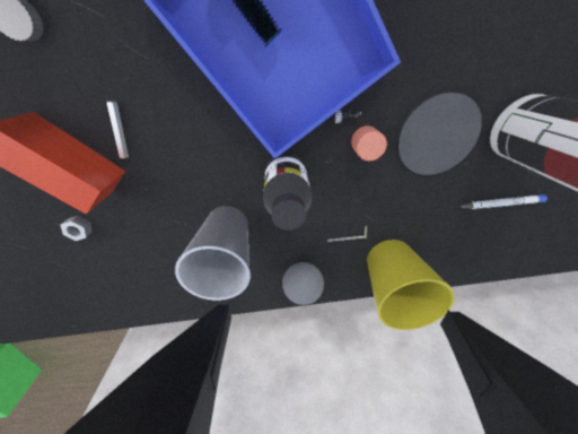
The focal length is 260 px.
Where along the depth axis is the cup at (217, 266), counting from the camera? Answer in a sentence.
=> The range from the camera to the cup at (217, 266) is 312 millimeters.
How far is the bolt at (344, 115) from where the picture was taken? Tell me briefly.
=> The scene depth at the bolt at (344, 115) is 267 millimeters.
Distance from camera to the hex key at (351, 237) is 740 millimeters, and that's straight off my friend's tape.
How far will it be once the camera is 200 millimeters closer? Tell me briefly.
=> That would be 540 millimeters.
